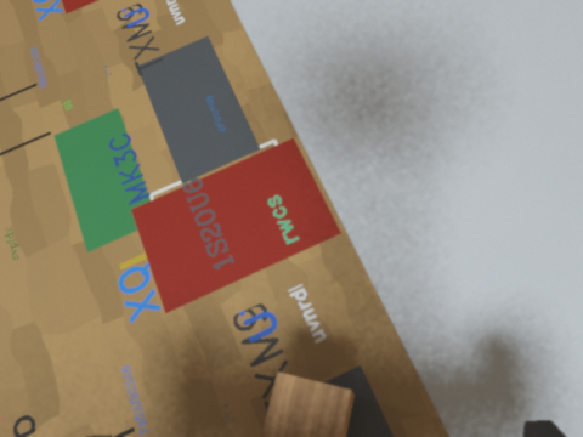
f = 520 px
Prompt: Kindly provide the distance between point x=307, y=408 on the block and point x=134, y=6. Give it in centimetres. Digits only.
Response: 22.8

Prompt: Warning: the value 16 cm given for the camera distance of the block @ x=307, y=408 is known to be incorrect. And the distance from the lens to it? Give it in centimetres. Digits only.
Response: 16.2

